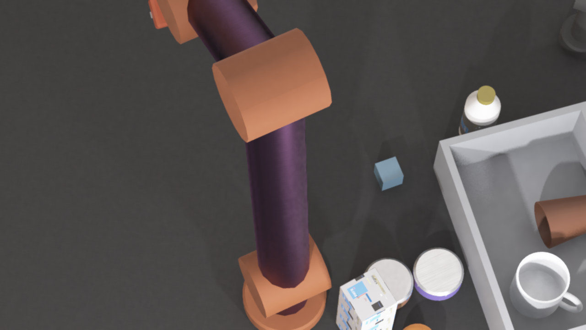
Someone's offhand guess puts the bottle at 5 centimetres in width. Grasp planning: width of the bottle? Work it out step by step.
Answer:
Depth ≈ 278.3 cm
Opposite edges: (464, 107), (497, 116)
Apparent size = √((497 − 464)² + (116 − 107)²) = 34 px
Focal length ≈ 1650 px
Real size = depth × apparent size / focal length = 278.3 × 34 / 1650 = 5.7 cm
